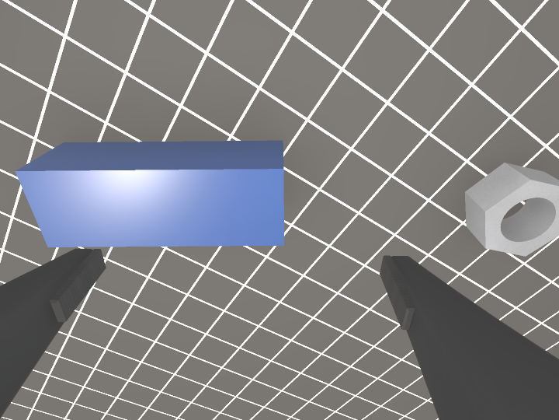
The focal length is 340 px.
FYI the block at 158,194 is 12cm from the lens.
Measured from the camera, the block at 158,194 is 12cm away.
